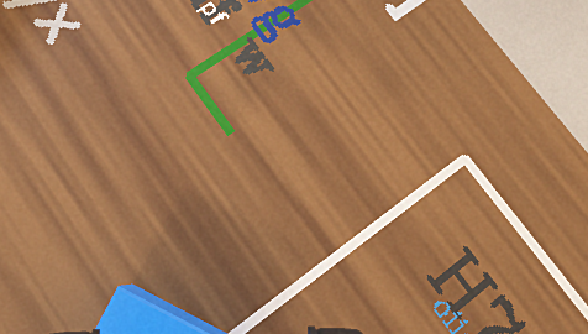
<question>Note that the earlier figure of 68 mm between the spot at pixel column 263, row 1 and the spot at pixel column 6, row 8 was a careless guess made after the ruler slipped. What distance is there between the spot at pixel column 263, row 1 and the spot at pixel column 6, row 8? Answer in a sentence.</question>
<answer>The vector from the spot at pixel column 263, row 1 to the spot at pixel column 6, row 8 has a length of 94 mm.</answer>
